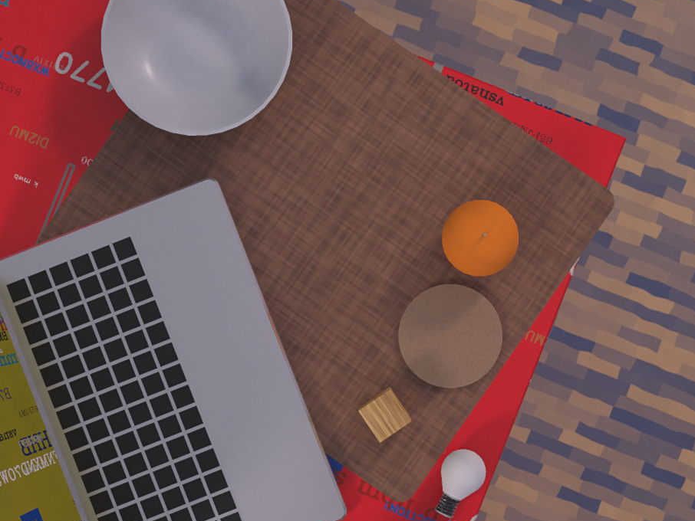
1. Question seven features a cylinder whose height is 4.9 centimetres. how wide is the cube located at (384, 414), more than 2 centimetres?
yes
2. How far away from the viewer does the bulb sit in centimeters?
about 83.2 centimetres
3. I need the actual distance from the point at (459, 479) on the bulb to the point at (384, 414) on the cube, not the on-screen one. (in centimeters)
about 8 centimetres
